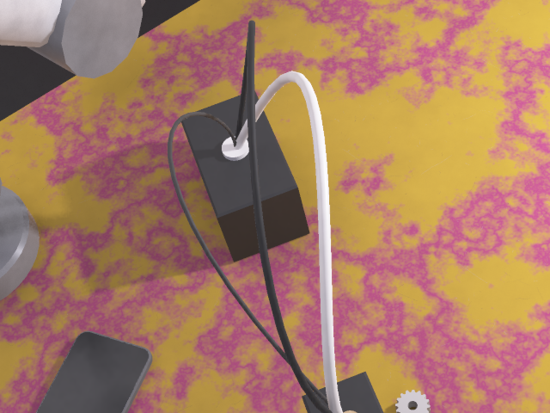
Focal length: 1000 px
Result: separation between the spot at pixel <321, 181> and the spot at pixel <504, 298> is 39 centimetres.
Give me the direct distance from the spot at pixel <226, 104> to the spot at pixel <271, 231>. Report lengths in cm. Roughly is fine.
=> 18 centimetres
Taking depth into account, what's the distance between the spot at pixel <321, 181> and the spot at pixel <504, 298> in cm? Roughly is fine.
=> 39 centimetres
